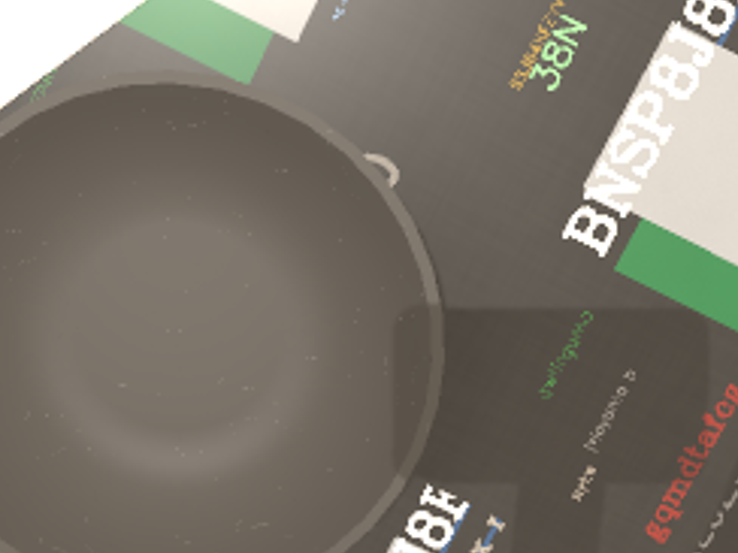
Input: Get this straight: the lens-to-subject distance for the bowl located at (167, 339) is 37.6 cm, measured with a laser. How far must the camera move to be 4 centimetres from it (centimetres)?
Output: 33.6 centimetres
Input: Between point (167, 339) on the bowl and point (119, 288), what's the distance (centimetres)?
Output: 1.8 centimetres
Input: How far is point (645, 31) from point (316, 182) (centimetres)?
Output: 9.3 centimetres
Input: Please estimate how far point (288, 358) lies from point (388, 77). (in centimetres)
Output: 7.7 centimetres
